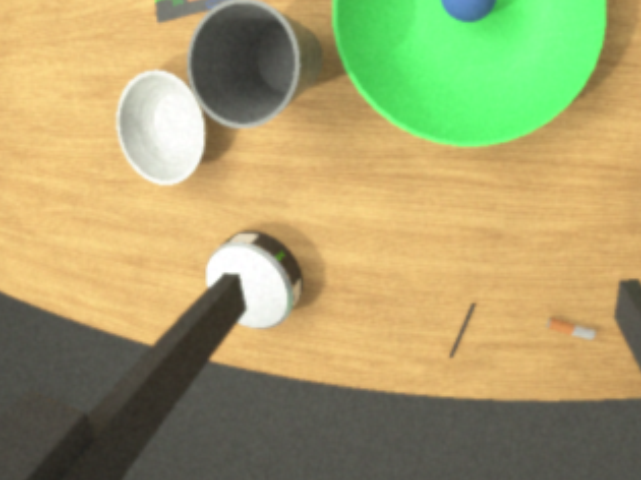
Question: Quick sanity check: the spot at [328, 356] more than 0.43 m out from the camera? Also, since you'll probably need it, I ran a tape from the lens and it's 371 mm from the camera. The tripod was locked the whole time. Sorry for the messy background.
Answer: No.

